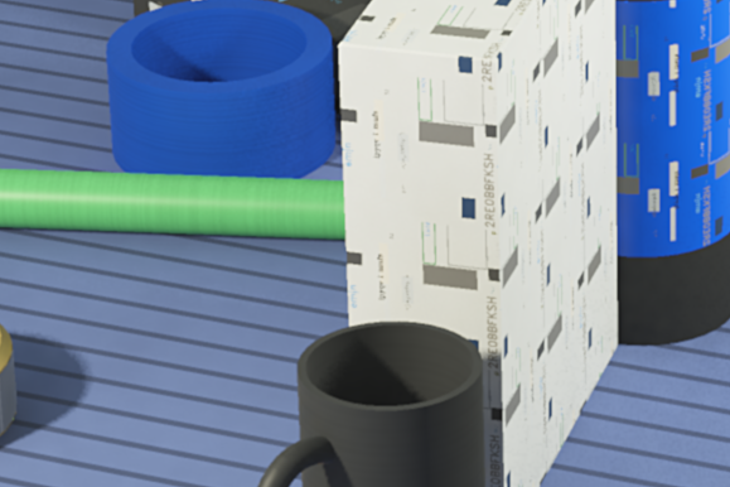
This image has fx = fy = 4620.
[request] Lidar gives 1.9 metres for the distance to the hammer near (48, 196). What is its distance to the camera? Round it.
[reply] The camera is 1.9 metres from the hammer near (48, 196).
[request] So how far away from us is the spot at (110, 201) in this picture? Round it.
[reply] 1.9 metres.
